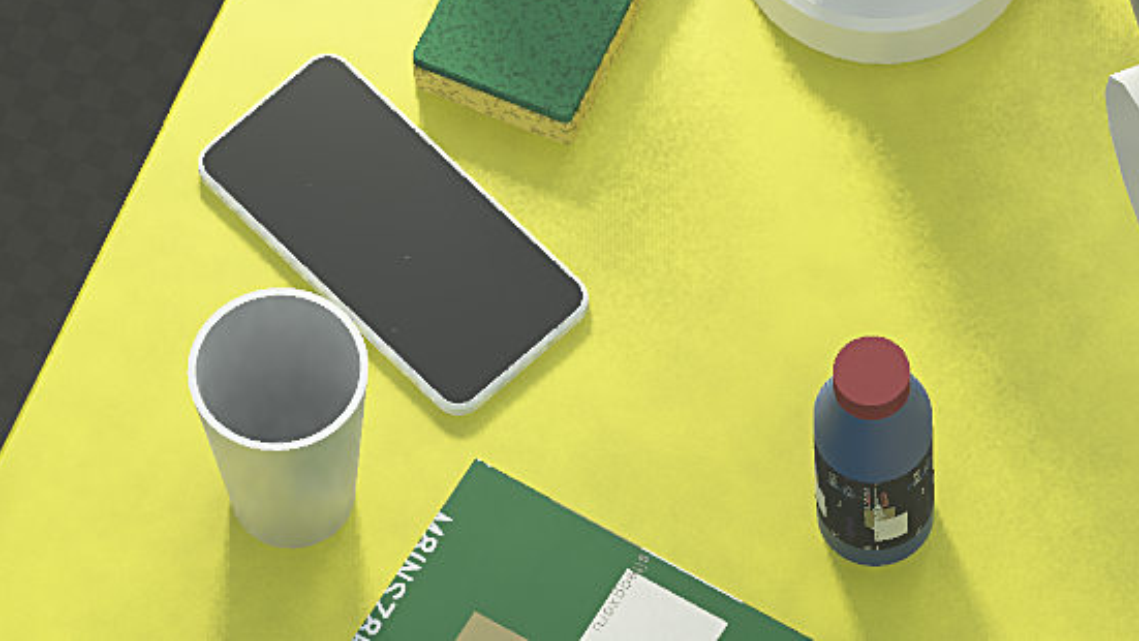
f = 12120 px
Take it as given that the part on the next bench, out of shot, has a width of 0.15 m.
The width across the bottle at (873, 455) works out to 0.05 m.
